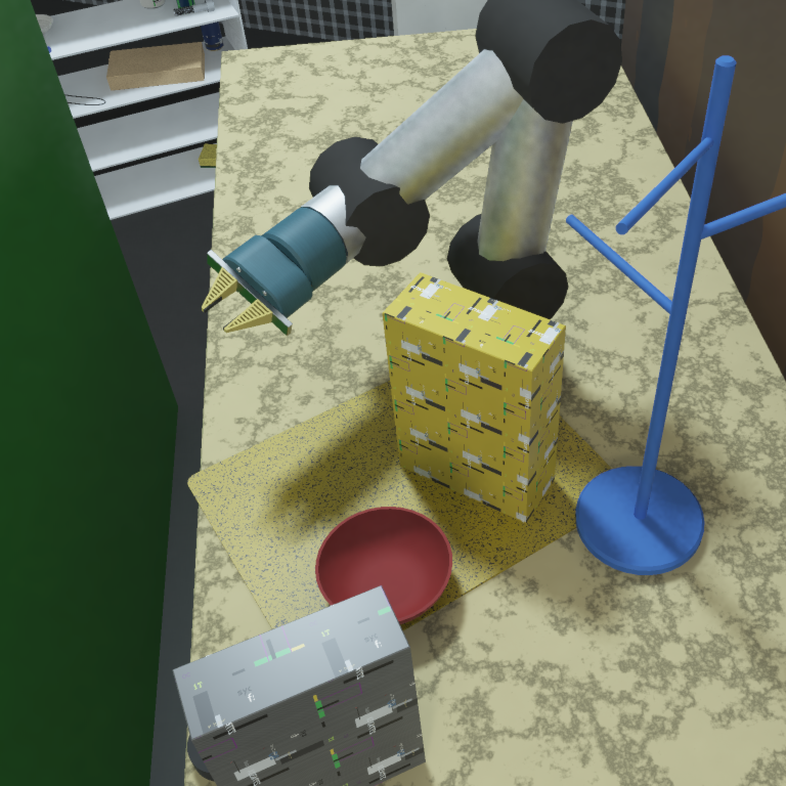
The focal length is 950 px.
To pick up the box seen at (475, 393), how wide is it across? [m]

0.177

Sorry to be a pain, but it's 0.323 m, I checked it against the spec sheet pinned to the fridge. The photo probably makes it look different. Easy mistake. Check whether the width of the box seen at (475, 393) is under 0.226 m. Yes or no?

No.

